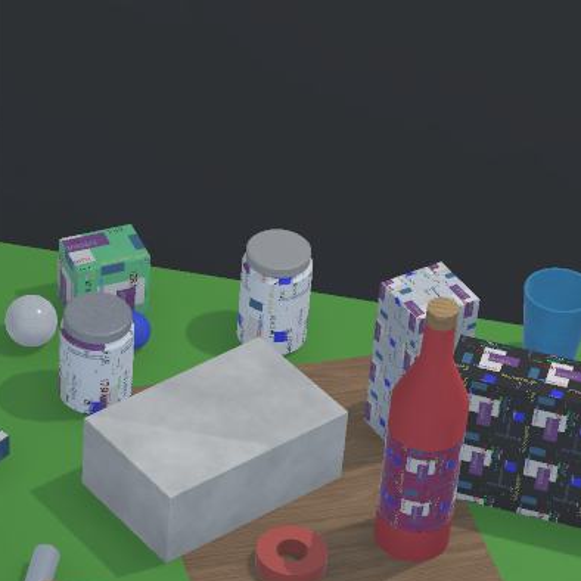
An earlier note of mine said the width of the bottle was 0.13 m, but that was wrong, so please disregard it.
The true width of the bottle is 0.07 m.
